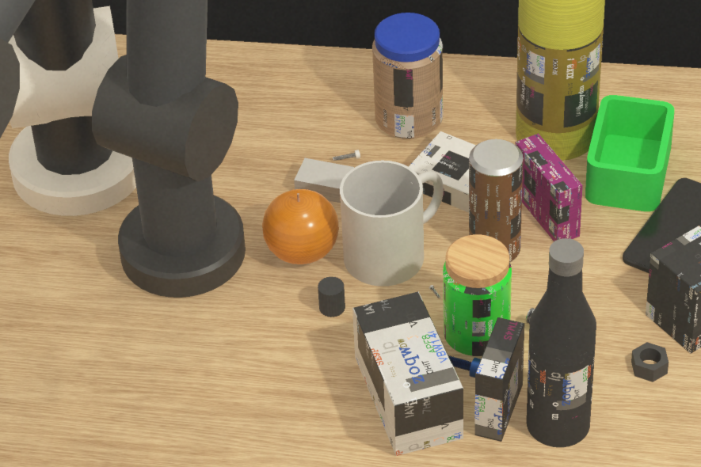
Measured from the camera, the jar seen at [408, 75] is 2.2 metres away.
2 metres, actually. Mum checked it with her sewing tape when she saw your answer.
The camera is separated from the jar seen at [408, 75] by 2 metres.
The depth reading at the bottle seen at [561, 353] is 1.7 metres.
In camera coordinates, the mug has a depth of 1.9 metres.
